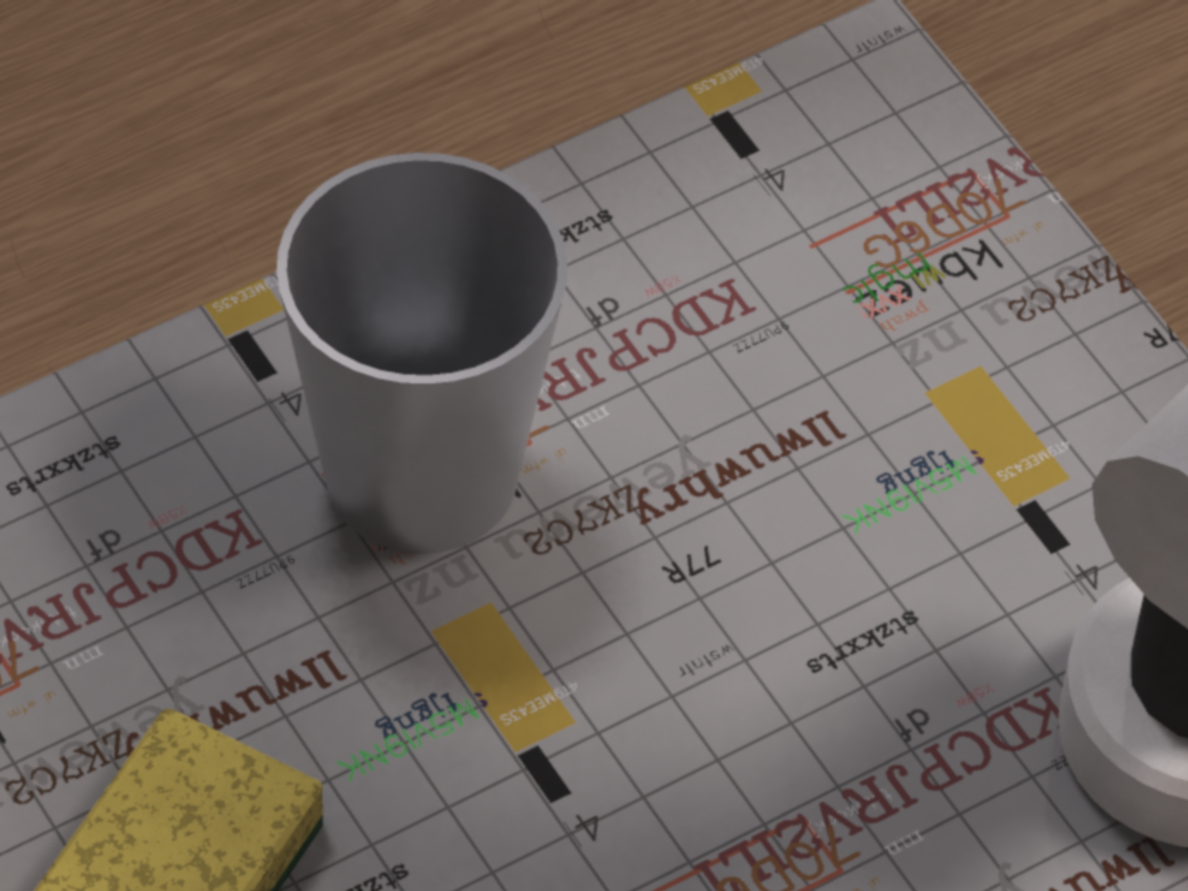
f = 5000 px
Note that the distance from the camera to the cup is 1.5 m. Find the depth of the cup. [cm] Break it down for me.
Distance = 150.0 cm (your figure)
There's nothing to calculate: the depth is 150.0 cm.
